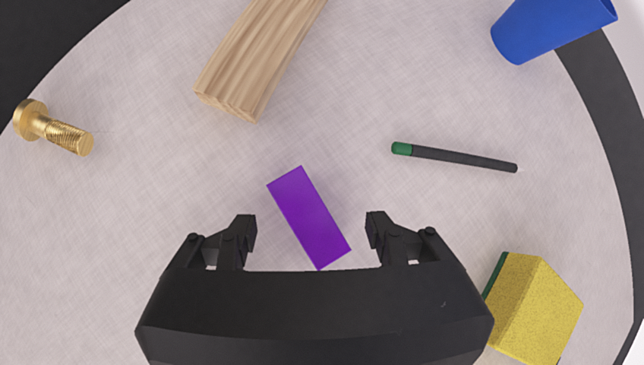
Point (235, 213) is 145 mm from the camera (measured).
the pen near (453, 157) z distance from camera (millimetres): 159
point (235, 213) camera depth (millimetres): 145
